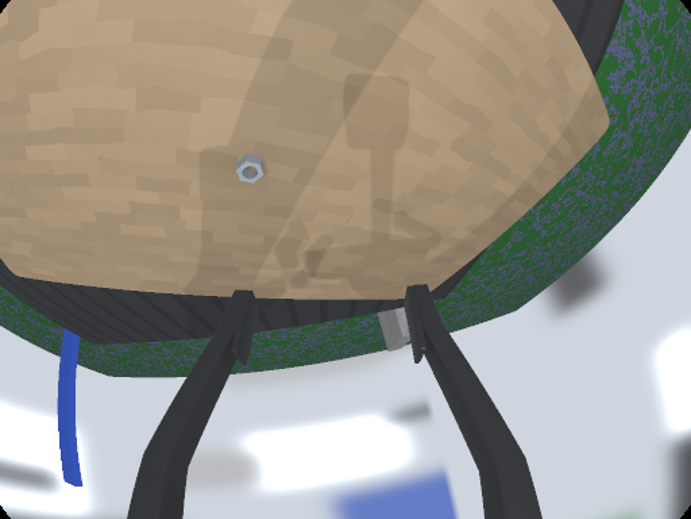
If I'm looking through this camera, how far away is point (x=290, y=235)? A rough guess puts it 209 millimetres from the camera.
Roughly 231 millimetres.
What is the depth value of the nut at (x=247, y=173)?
The depth is 161 millimetres.
